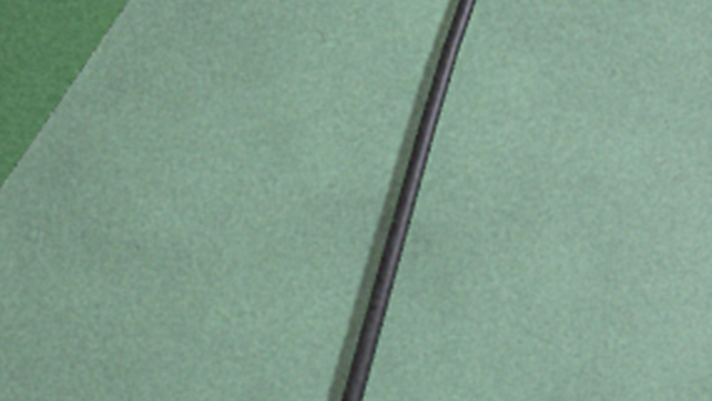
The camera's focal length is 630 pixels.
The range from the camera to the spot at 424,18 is 19.8 cm.
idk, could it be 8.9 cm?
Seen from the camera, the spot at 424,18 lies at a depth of 19.8 cm.
